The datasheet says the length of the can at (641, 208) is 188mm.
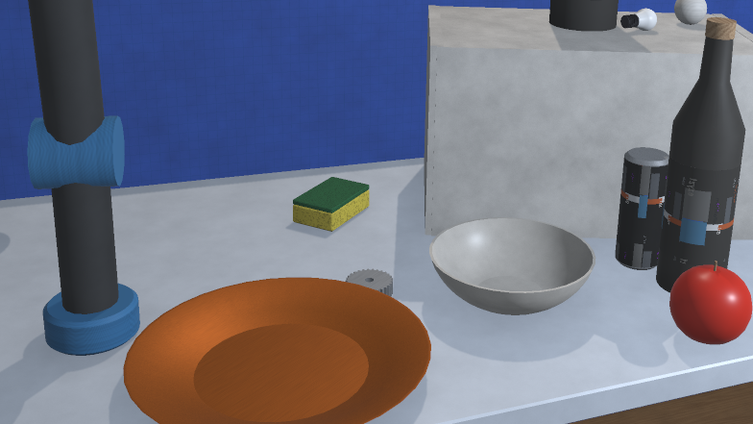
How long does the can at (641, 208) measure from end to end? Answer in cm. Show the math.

True size ≈ 18.8 cm (your figure)
So the length is 18.8 cm.
